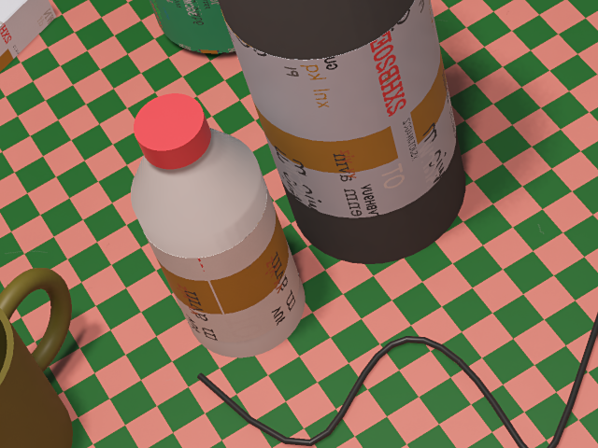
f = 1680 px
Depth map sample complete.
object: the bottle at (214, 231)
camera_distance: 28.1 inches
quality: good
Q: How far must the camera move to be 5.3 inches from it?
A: 22.8 inches
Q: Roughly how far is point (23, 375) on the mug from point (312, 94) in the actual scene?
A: Around 6.9 inches
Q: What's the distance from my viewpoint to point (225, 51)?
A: Around 35.4 inches
